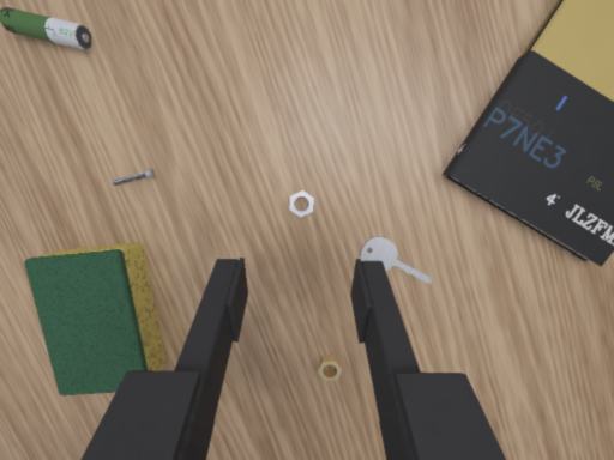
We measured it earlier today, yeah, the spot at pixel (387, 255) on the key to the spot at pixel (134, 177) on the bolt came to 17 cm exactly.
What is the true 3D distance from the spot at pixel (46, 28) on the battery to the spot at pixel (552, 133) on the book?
29.4 cm.
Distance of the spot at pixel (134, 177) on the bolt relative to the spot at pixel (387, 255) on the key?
17 cm.
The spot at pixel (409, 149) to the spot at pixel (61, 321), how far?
24.1 cm.
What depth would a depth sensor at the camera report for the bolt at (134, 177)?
18.7 cm.
